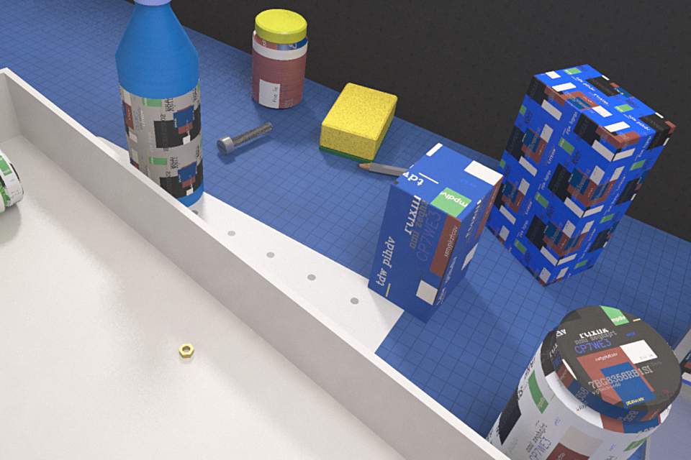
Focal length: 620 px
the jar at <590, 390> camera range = 0.33 m
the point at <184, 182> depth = 0.57 m
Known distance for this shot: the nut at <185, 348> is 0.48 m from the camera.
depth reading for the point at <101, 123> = 0.68 m
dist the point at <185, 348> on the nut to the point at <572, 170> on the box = 0.34 m
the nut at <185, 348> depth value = 0.48 m
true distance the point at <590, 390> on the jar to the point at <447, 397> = 0.17 m
